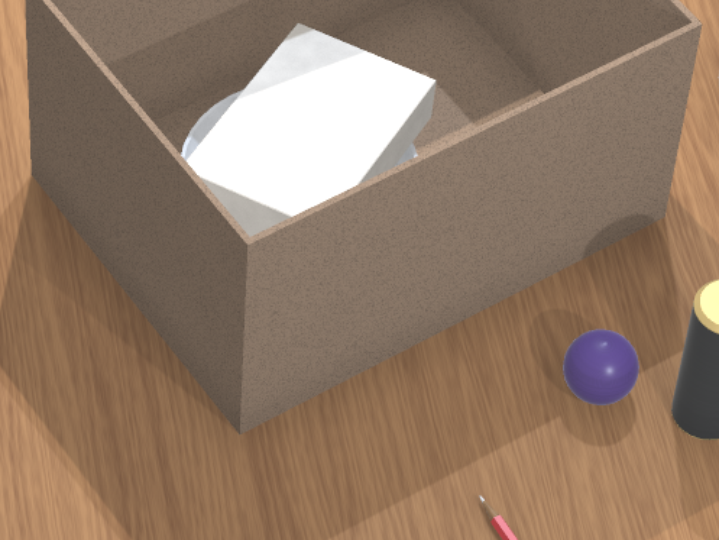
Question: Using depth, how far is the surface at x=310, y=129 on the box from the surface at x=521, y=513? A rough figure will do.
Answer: Approximately 0.3 m.

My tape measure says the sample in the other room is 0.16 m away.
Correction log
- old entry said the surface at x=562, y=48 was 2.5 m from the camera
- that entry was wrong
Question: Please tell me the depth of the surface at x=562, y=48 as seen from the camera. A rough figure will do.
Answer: Approximately 2.6 m.

